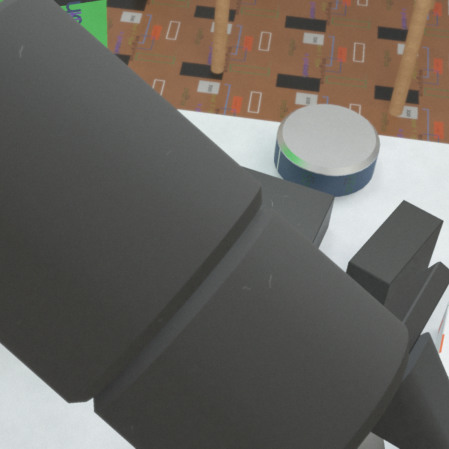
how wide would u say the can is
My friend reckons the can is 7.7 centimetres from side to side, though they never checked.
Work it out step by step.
Distance ≈ 84.6 cm
Edge pixels: (278, 130), (375, 165)
Size in pixels = sqrt((375 - 278)^2 + (165 - 130)^2) = 103 px
Focal length ≈ 1030 px
Actual size = distance * size in pixels / focal length = 84.6 * 103 / 1030 = 8.5 cm
